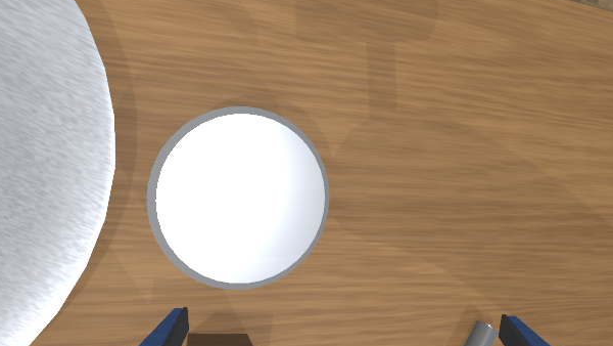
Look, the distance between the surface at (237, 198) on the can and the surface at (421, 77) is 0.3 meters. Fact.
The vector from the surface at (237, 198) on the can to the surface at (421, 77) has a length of 0.3 meters.
